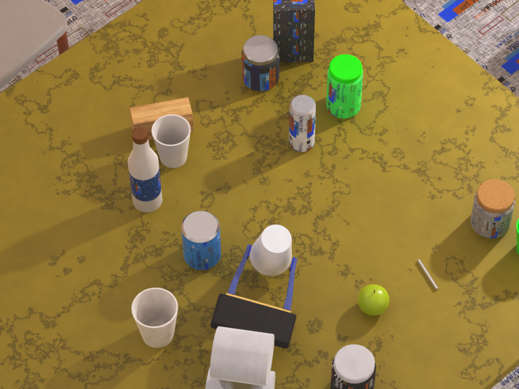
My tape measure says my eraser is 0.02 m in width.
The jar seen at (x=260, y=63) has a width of 0.08 m.
